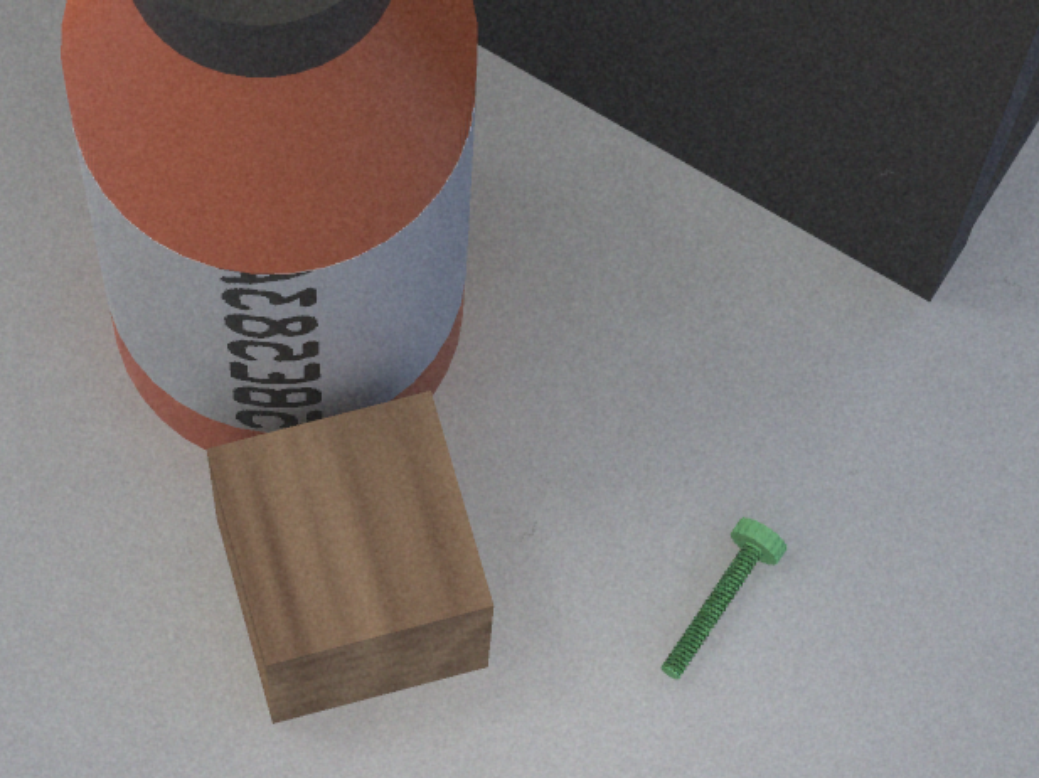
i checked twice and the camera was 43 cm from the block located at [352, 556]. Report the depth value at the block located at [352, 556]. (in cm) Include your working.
Depth = 43.0 cm (from the question)
There's nothing to calculate: the depth is 43.0 cm.
